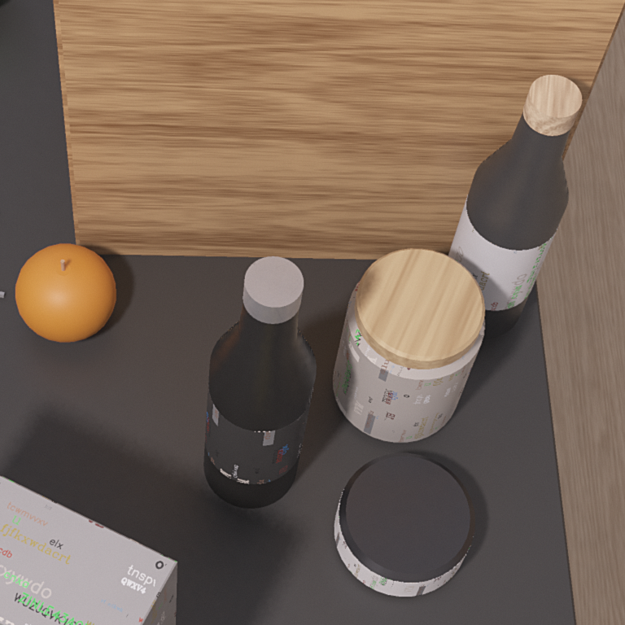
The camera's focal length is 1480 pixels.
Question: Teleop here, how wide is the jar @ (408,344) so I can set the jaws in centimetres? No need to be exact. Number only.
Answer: 8

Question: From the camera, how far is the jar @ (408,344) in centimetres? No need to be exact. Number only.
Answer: 87

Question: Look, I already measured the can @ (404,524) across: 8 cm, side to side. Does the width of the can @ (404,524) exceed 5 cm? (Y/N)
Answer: Y

